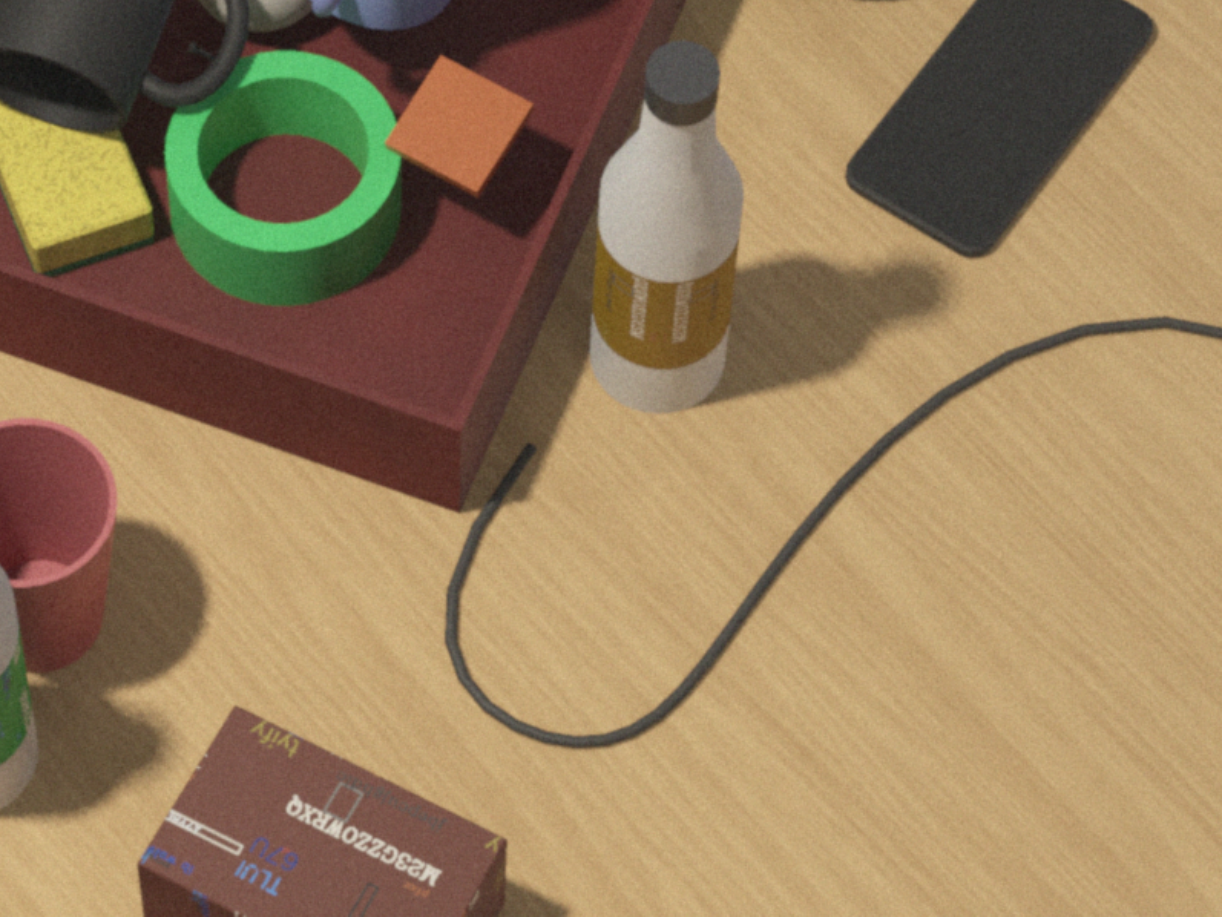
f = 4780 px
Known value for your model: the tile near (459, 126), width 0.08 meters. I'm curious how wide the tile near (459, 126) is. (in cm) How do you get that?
True size ≈ 8.0 cm (as stated)
Answer: 8.0 cm
